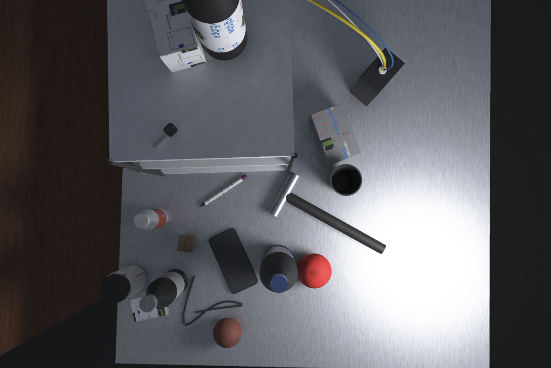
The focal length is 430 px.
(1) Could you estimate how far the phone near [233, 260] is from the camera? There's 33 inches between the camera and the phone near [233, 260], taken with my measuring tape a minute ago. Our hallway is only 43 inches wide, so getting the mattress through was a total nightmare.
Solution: 33 inches
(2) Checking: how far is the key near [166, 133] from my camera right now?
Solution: 23 inches
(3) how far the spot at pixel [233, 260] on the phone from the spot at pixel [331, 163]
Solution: 10 inches
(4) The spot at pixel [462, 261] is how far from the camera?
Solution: 33 inches
